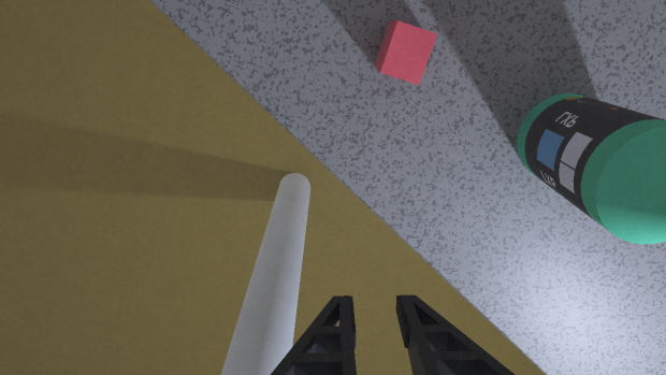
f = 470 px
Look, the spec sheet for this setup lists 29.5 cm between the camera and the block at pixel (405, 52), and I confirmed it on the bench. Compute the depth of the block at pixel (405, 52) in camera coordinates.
29.5 cm
